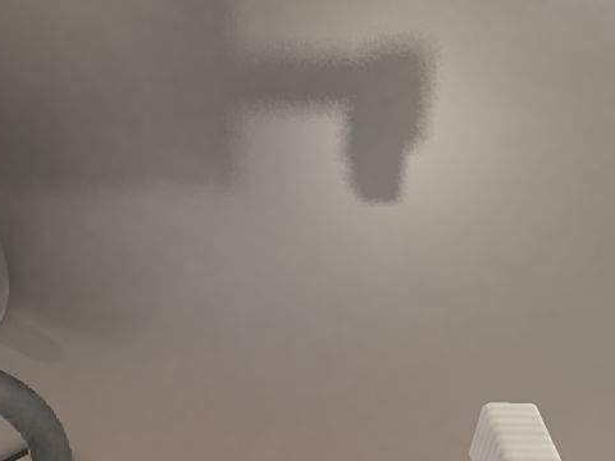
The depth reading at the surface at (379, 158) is 141 millimeters.
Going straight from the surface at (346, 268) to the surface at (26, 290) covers 89 millimeters.
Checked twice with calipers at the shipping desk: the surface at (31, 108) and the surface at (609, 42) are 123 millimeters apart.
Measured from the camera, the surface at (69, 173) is 131 millimeters away.
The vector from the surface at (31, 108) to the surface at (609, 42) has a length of 123 millimeters.
